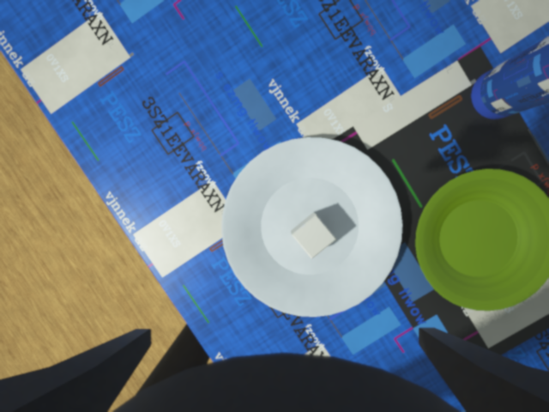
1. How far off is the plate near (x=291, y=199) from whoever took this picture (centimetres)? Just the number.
33.8
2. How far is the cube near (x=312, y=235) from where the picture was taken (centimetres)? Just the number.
30.6
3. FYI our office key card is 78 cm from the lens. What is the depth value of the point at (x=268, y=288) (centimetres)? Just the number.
33.2
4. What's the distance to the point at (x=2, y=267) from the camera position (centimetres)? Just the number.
121.7
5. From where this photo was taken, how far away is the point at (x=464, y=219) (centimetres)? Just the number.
33.4
